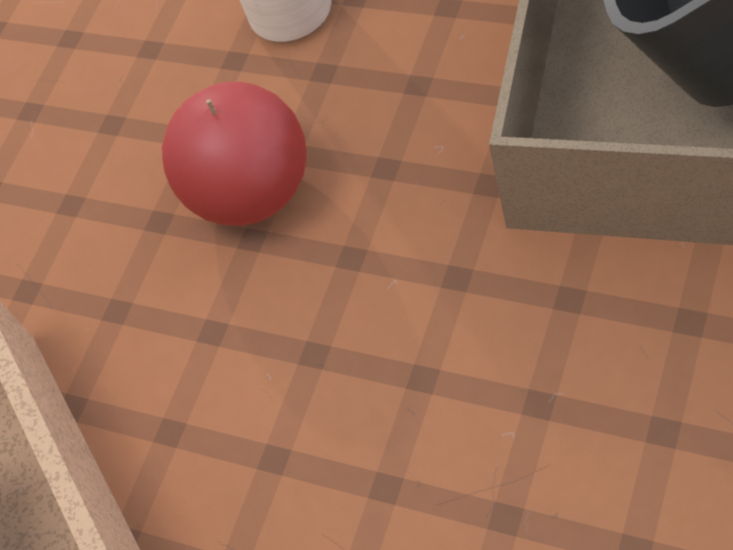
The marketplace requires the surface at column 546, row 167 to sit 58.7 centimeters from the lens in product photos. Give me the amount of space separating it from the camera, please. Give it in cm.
60.8 centimetres or so.
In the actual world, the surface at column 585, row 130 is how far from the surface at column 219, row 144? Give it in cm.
Straight line: 19.9 centimetres.
